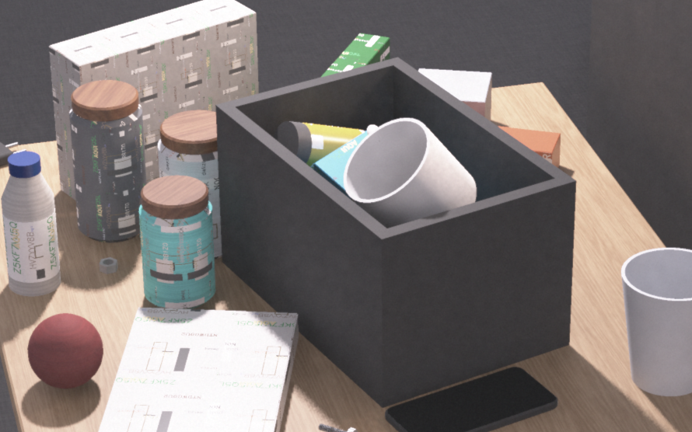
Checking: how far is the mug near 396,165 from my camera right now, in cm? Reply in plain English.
The mug near 396,165 is at a depth of 214 cm.

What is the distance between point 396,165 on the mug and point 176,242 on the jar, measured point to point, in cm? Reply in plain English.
Measured in 3D, the distance from point 396,165 on the mug to point 176,242 on the jar is 22 cm.

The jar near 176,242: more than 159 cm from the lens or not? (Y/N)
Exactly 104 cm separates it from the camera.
N

